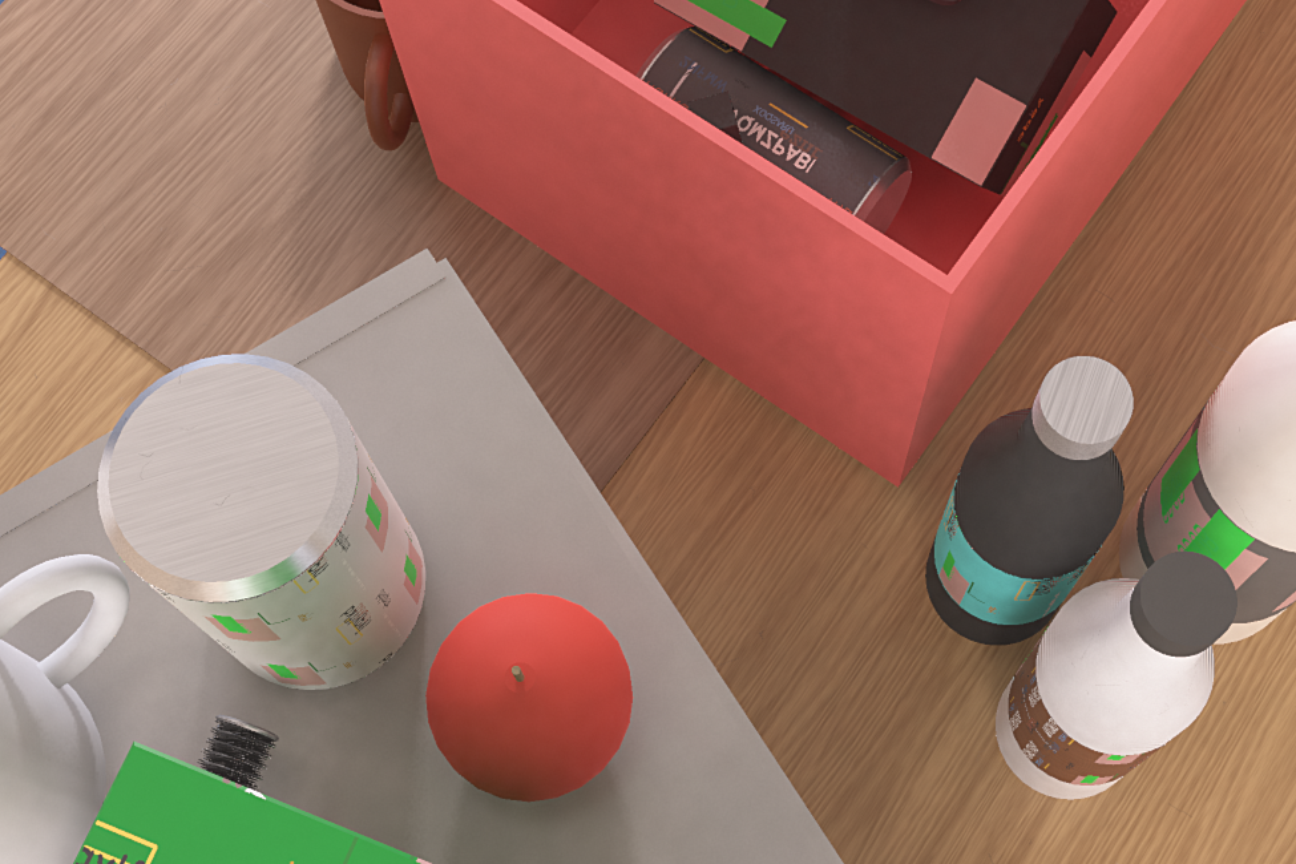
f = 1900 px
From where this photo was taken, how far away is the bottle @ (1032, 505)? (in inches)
About 26.1in.
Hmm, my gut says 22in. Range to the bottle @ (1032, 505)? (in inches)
Looks like 26.1in.
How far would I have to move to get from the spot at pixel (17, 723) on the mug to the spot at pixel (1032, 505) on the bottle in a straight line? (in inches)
13.3in
